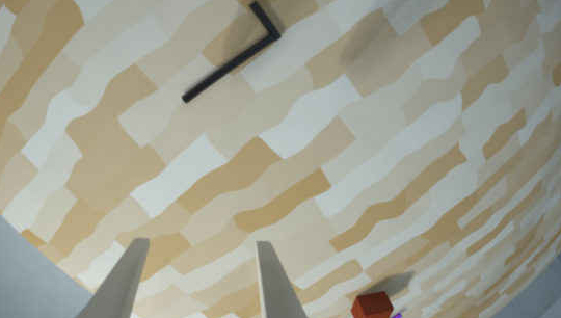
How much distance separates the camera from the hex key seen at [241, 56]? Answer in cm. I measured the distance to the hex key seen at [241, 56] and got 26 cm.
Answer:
26 centimeters.
